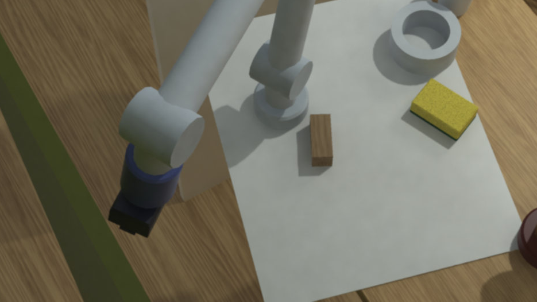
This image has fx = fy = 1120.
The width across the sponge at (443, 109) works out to 0.06 m.
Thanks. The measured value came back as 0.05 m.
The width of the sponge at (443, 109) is 0.05 m.
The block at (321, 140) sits 1.33 m from the camera.
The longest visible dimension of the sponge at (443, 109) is 0.07 m.
